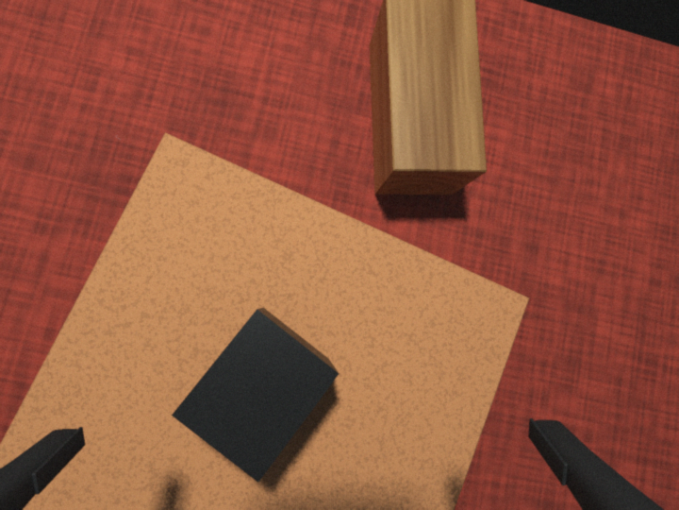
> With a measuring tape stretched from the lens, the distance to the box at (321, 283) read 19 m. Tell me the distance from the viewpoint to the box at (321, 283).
It looks closer to 19.2 centimetres, so I'd double-check that 19 m.
